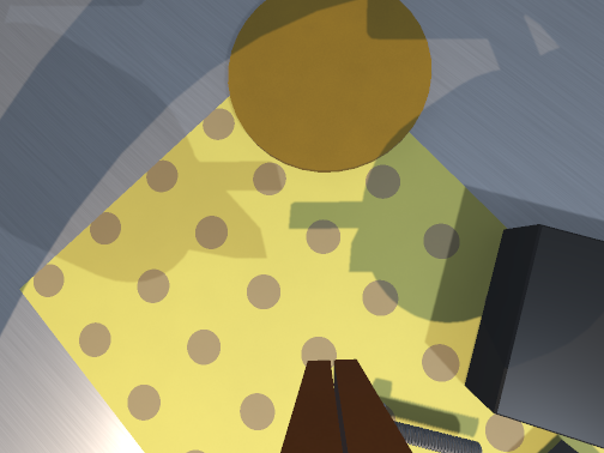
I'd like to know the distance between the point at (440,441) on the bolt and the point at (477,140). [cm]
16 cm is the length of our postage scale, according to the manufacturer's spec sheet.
14
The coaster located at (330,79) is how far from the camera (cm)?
16.6
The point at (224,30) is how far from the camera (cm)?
17.8
